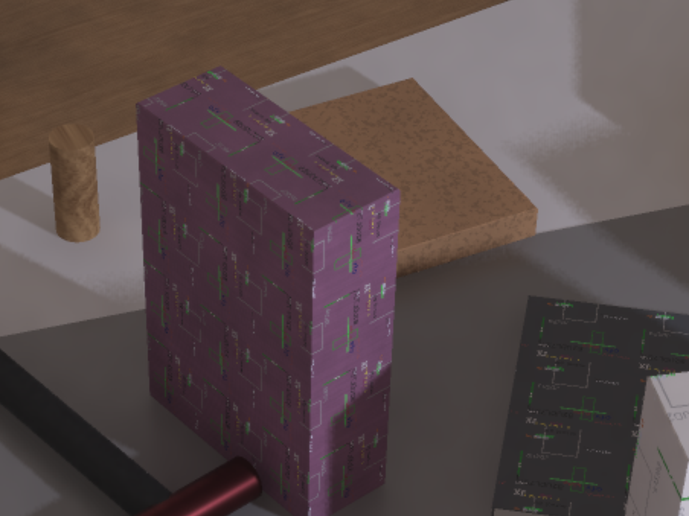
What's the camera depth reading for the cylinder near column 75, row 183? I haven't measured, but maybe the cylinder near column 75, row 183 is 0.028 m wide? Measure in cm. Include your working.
Actual size ≈ 2.8 cm
Edges: (52, 184), (96, 181)
Apparent size = sqrt((96 - 52)^2 + (184 - 181)^2) = 44 px
Focal length ≈ 2230 px
Depth = focal length * actual size / apparent size = 2230 * 2.8 / 44 = 141.9 cm
